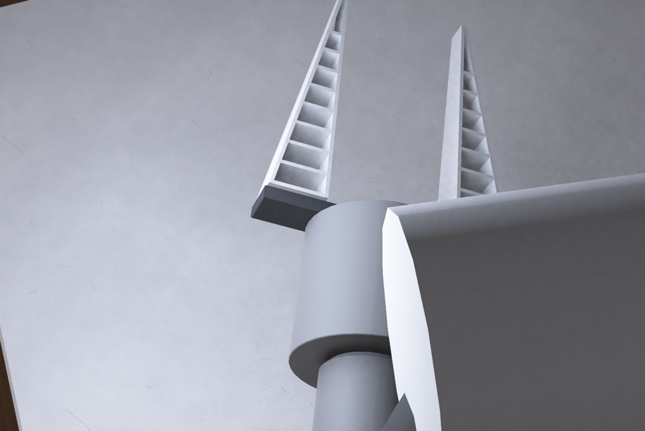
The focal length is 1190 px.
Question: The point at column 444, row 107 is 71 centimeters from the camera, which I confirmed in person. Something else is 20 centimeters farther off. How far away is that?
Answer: 91 centimeters

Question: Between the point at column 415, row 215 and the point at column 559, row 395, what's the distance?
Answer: 5.8 centimeters

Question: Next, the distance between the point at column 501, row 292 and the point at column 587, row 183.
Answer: 5.5 centimeters

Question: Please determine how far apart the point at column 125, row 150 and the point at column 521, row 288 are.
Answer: 44.7 centimeters

